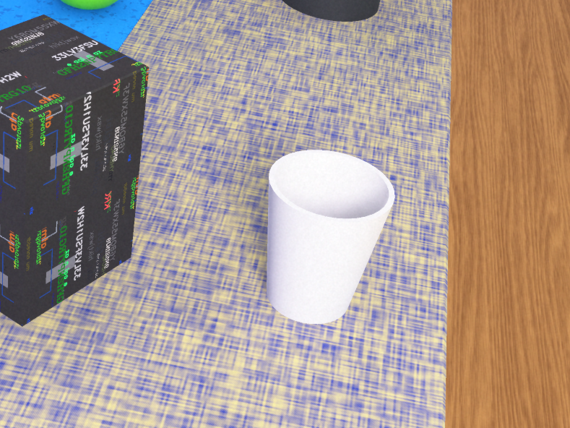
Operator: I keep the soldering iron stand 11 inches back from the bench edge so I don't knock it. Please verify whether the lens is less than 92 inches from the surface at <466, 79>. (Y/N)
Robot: N.
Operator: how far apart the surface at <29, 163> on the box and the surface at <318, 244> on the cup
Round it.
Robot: Around 6 inches.
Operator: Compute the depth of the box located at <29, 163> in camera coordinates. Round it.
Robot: Around 20 inches.
